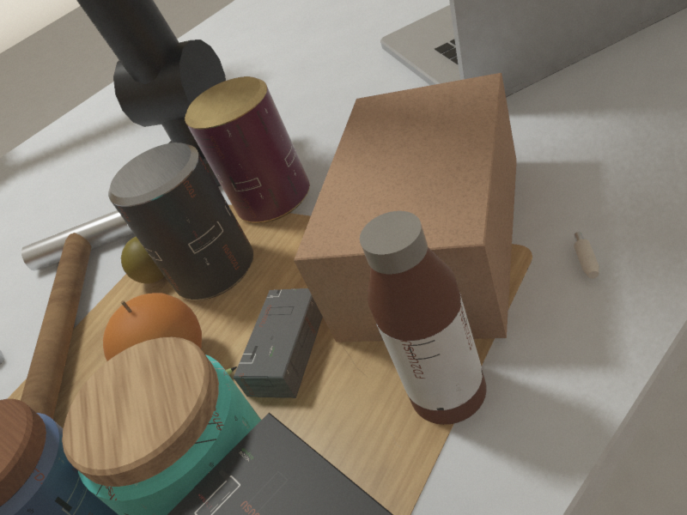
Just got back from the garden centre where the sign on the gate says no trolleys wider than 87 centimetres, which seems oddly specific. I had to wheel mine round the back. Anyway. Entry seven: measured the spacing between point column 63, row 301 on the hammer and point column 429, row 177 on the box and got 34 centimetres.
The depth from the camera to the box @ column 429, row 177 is 40.1 centimetres.
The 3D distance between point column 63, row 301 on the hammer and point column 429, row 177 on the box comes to 34 centimetres.
